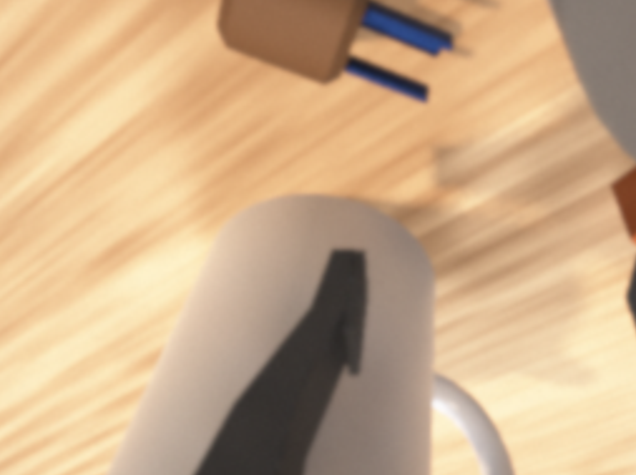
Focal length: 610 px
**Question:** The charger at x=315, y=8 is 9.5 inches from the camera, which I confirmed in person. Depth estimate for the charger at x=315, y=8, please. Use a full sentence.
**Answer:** The depth of the charger at x=315, y=8 is 9.5 inches.

